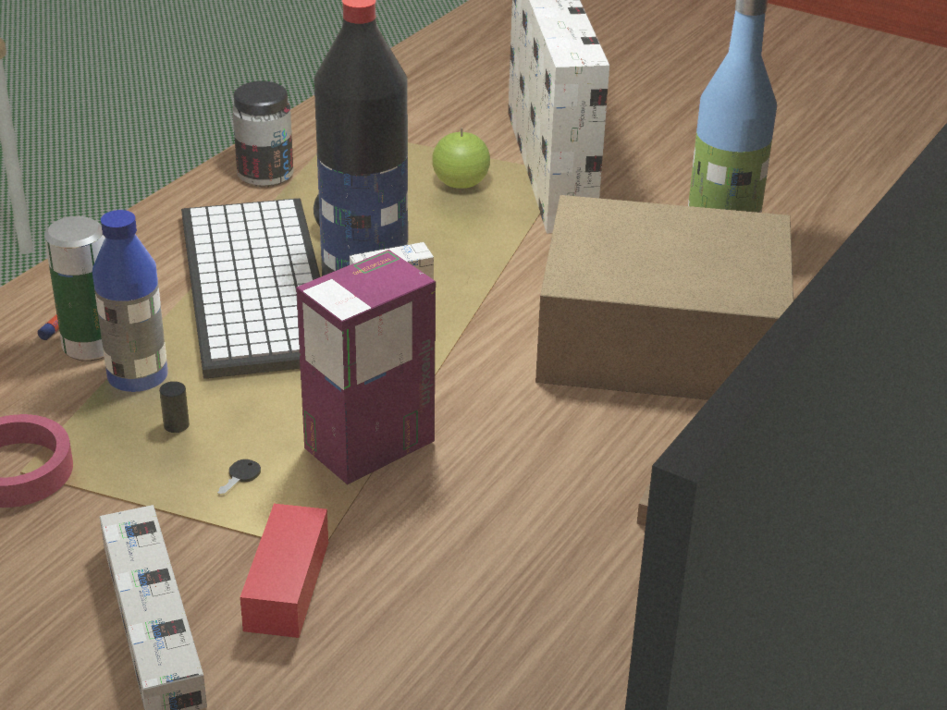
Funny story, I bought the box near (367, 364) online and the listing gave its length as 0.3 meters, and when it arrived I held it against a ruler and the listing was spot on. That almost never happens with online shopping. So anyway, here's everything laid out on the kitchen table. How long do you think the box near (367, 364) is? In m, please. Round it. 0.3 meters.
